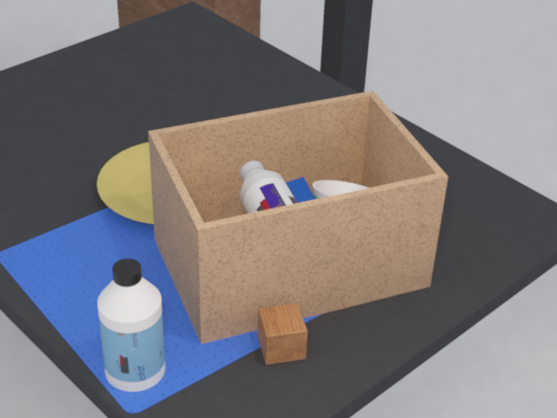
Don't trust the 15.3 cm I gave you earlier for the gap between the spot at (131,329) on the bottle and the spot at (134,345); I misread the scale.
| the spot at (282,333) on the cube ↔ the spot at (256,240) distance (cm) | 10.9 |
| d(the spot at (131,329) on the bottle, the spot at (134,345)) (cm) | 2.4 |
